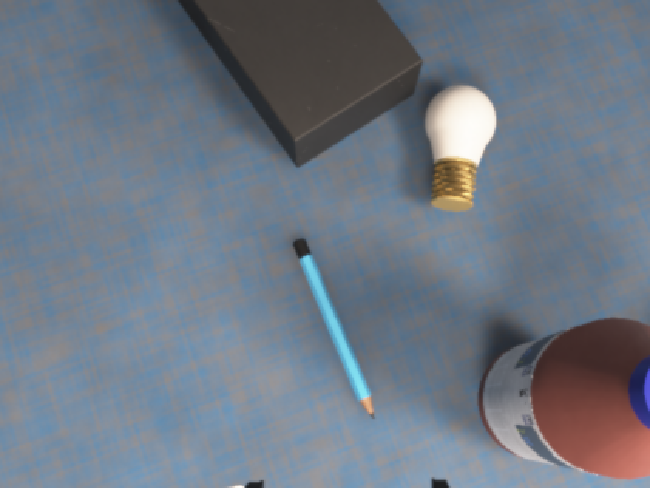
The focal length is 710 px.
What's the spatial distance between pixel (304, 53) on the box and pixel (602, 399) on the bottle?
254 mm
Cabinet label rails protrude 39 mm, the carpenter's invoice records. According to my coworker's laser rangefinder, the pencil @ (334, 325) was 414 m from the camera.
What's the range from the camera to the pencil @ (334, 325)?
I think there's been a mix-up: it looks like 414 mm, not 414 m.
